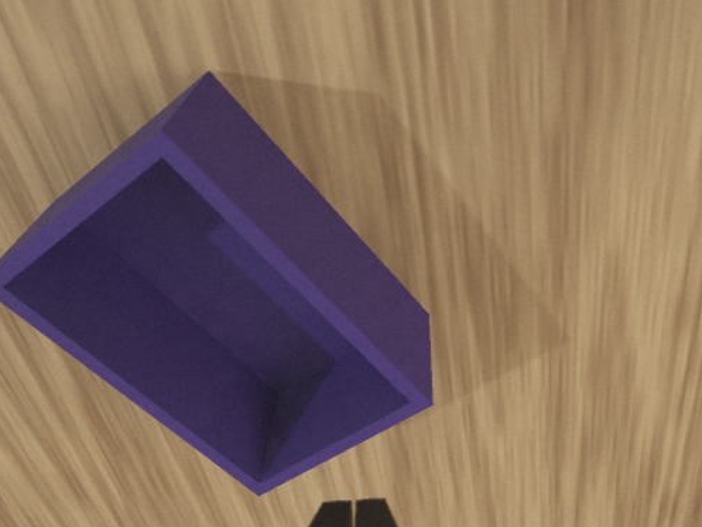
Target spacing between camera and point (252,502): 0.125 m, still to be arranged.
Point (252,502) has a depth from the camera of 0.272 m.
